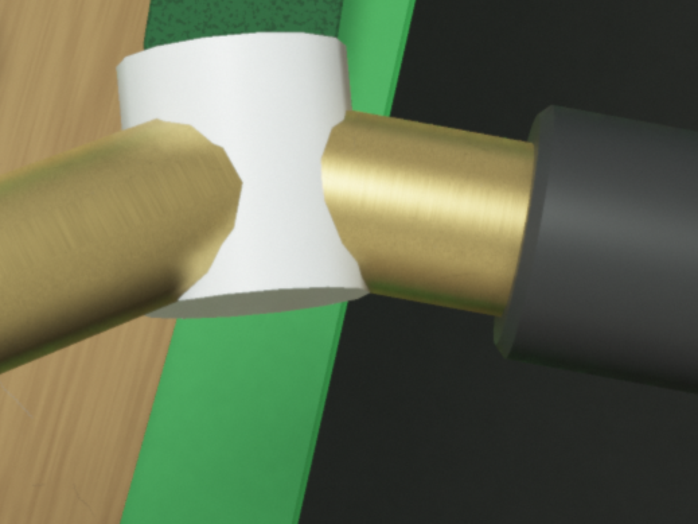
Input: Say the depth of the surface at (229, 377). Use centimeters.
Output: approx. 109.2 centimeters
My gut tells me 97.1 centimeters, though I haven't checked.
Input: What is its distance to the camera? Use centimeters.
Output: approx. 109.2 centimeters
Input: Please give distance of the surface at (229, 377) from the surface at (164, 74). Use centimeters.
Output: approx. 29.3 centimeters
